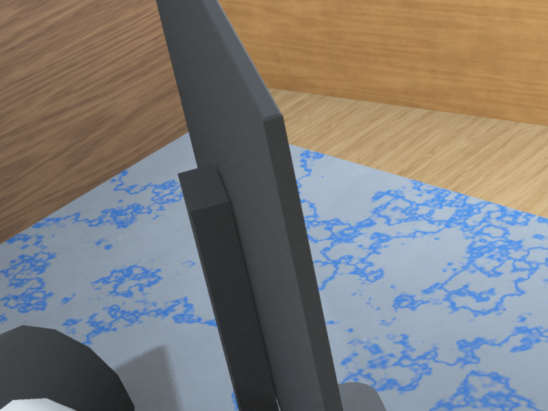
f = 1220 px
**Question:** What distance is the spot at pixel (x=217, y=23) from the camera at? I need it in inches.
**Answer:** Around 22.1 inches.

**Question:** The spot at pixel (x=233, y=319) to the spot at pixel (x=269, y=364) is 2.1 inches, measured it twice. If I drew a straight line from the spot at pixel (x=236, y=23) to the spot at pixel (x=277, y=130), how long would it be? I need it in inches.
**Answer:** 117.3 inches

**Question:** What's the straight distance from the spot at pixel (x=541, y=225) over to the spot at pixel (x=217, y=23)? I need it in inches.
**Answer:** It comes to 27.7 inches.

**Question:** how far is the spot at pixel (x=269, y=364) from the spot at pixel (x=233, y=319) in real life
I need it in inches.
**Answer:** 2.1 inches

